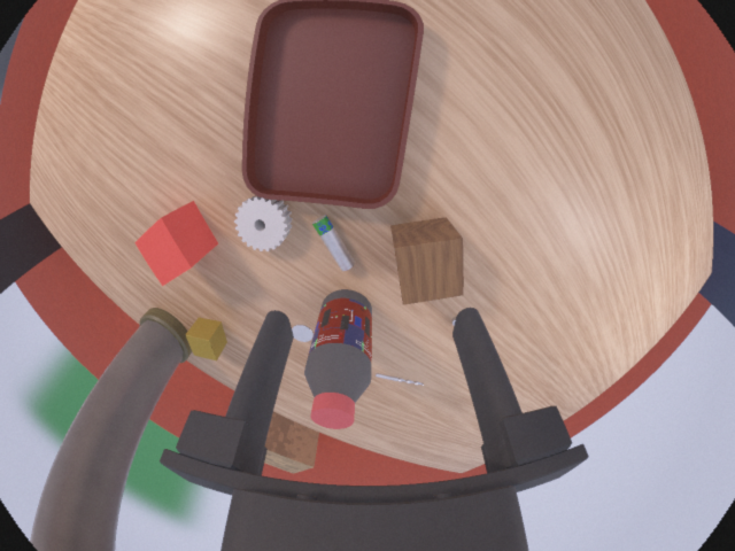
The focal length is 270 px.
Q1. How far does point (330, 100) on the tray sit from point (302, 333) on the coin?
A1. roughly 0.232 m

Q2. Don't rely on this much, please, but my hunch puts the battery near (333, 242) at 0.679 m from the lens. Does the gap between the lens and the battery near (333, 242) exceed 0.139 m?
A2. yes

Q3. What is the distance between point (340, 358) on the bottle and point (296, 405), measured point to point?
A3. roughly 0.249 m

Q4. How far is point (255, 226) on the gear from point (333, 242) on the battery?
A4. roughly 0.069 m

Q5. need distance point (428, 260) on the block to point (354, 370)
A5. roughly 0.094 m

